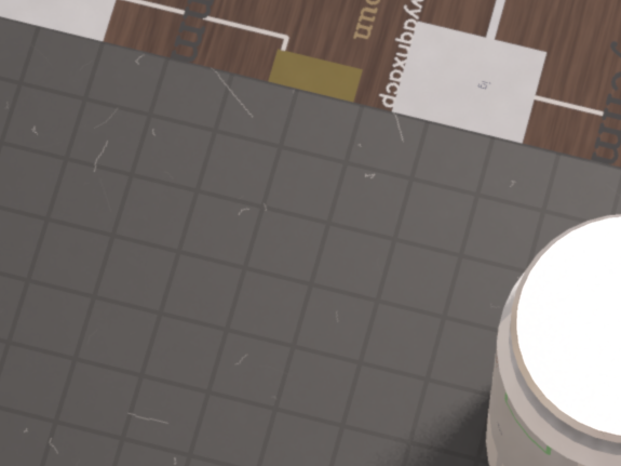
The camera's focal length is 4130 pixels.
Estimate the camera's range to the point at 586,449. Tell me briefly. Maybe 1.26 meters.
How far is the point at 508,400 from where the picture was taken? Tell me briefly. Approximately 1.28 meters.
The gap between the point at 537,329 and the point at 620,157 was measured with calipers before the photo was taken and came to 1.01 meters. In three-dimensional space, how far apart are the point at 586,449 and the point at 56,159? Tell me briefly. Straight line: 0.24 meters.
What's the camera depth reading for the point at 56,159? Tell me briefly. Depth: 1.41 meters.
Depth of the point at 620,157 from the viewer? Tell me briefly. The depth is 2.27 meters.
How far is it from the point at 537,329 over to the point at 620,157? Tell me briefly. It comes to 1.01 meters.
